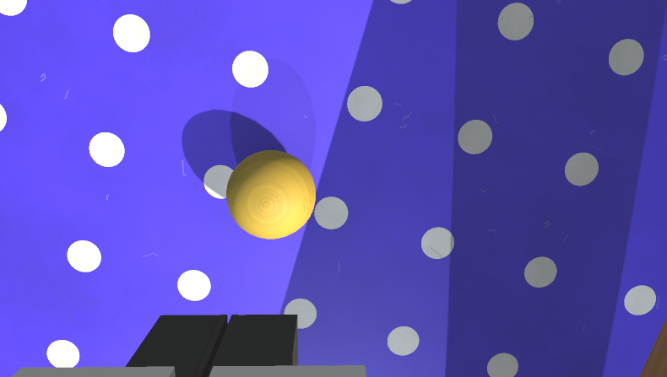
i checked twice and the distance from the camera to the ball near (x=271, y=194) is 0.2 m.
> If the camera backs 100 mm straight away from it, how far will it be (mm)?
300 mm
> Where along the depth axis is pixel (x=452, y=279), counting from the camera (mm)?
around 249 mm
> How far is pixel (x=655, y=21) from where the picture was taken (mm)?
around 225 mm
